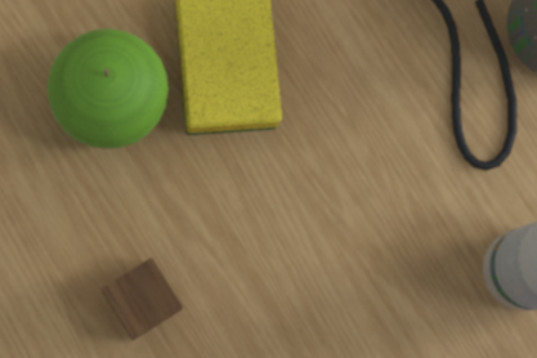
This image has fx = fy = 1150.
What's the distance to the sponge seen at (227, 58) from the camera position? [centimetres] About 74.9 centimetres from the camera.
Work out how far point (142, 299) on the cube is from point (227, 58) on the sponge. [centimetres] Straight line: 16.6 centimetres.
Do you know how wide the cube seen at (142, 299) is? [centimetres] The cube seen at (142, 299): about 3.8 centimetres.
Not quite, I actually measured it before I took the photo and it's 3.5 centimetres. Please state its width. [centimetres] You said it's 3.5 centimetres.
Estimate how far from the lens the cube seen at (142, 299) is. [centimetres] It's 65.5 centimetres away.
